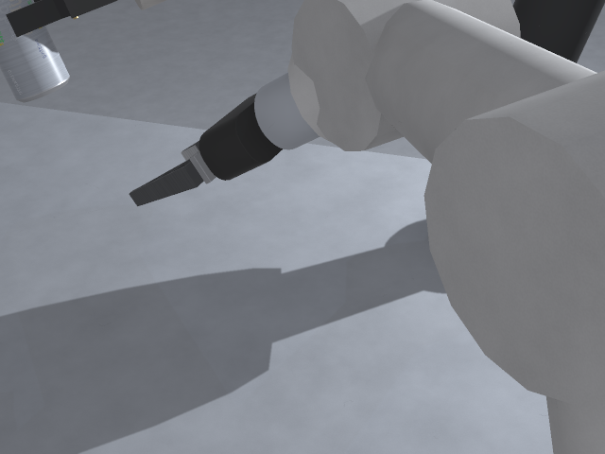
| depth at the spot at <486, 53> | 43 centimeters |
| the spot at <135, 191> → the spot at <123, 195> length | 28.9 centimeters |
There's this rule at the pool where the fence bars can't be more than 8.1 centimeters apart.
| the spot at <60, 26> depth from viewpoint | 372.1 centimeters |
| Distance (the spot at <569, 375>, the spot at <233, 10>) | 362.1 centimeters |
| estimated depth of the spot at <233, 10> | 379.3 centimeters |
